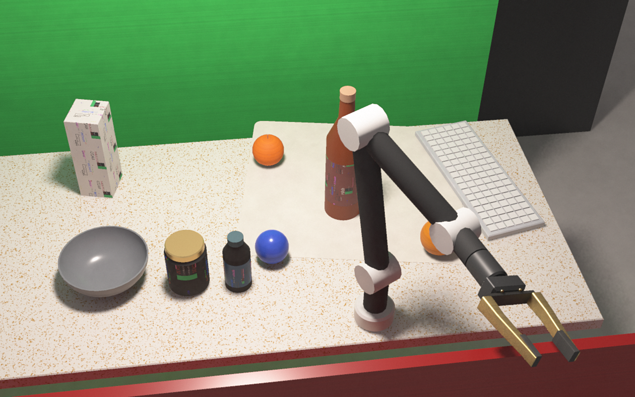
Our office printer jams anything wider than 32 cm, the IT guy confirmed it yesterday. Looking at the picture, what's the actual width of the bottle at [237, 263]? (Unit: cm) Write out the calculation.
Depth ≈ 157.7 cm
Opposite edges: (223, 262), (250, 260)
Size in the image = √((250 − 223)² + (262 − 260)²) = 27 px
Focal length ≈ 860 px
Actual size = depth × size in the image ÷ focal length = 157.7 × 27 ÷ 860 = 5.0 cm
